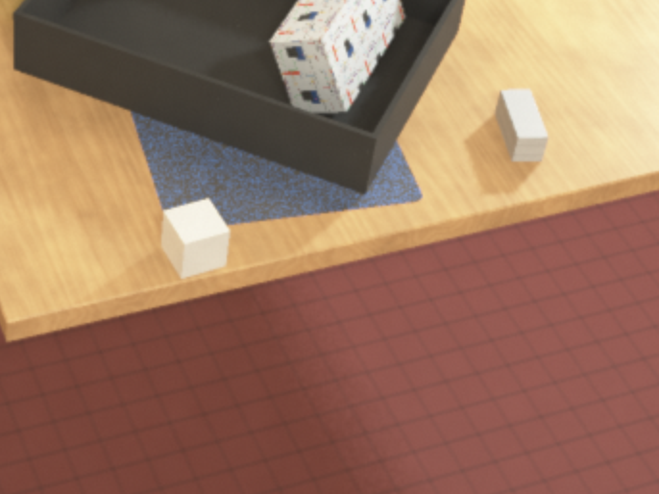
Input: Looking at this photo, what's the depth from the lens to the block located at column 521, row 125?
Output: 1.79 m
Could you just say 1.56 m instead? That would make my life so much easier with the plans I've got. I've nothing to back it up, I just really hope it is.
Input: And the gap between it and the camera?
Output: 1.79 m
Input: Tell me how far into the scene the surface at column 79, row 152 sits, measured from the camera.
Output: 1.73 m
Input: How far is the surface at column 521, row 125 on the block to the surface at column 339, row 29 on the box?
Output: 0.21 m
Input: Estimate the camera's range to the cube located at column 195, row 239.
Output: 1.59 m
